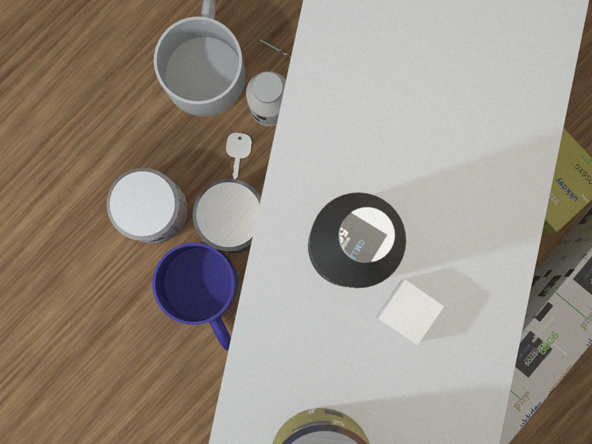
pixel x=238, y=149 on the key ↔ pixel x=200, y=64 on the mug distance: 10.3 cm.
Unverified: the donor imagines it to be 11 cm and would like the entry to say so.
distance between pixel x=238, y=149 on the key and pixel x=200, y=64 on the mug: 10.3 cm.
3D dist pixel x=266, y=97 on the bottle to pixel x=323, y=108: 33.1 cm.
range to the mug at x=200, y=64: 137.3 cm.
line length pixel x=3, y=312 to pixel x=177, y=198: 25.7 cm.
